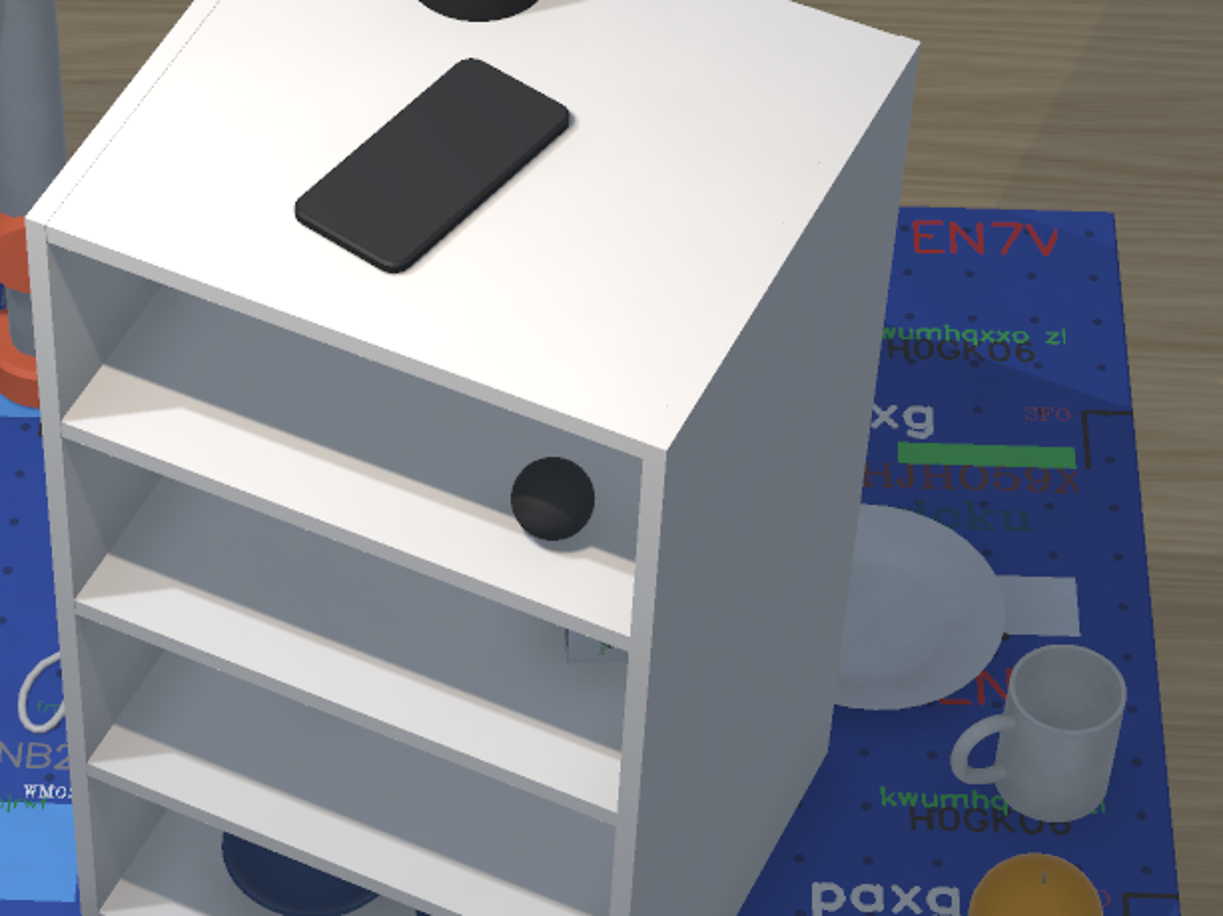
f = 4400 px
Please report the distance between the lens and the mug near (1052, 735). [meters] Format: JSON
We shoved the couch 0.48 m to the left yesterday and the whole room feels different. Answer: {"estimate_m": 2.63}
